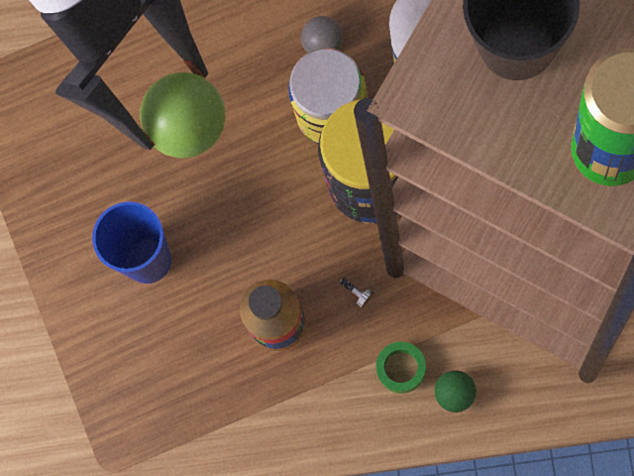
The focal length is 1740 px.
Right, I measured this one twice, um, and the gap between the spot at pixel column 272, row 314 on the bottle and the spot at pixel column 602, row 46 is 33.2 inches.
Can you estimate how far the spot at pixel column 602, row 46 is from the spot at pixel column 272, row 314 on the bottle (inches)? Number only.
33.2

